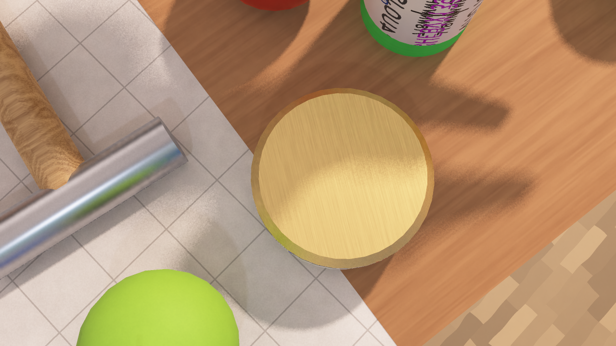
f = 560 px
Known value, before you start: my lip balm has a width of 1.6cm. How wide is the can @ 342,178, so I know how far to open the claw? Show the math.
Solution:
Distance from the camera ~ 25.7 cm
Endpoints: (256, 207), (429, 149)
Apparent span = sqrt((429 - 256)**2 + (207 - 149)**2) = 182 px
Physical span = distance from the camera * apparent span / focal length = 25.7 * 182 / 560 = 8.4 cm
